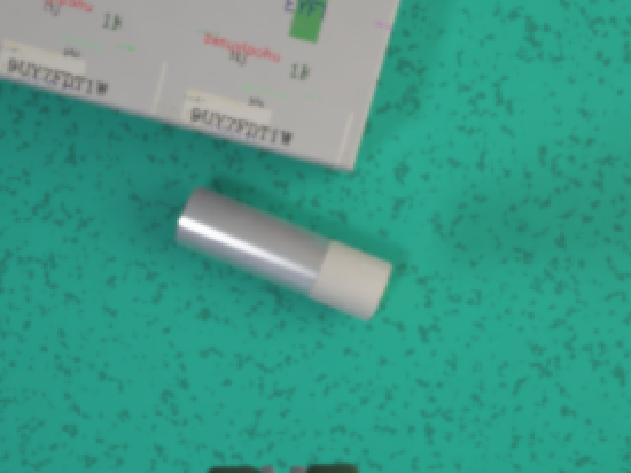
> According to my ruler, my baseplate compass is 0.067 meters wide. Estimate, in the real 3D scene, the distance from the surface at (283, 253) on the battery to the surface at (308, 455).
About 0.08 meters.
